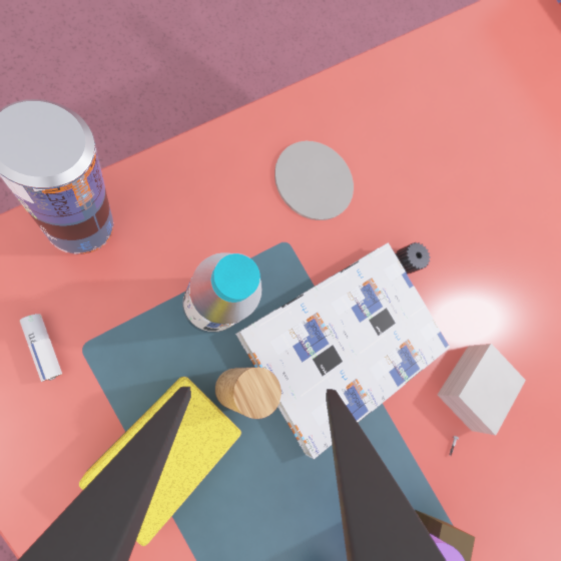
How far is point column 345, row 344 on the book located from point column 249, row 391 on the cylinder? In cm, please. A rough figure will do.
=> roughly 13 cm
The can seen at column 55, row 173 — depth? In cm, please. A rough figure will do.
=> roughly 20 cm
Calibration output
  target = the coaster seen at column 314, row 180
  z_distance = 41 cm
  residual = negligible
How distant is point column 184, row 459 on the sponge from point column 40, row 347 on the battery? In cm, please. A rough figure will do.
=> roughly 14 cm
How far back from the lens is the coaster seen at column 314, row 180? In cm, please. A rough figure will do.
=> 41 cm
